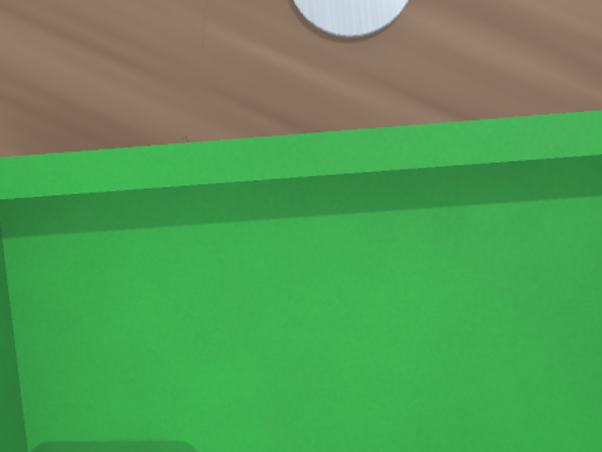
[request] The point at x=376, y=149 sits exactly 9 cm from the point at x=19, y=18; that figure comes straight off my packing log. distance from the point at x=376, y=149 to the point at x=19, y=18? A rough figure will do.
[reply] 9 cm
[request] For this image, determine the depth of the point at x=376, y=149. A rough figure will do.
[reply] 12 cm
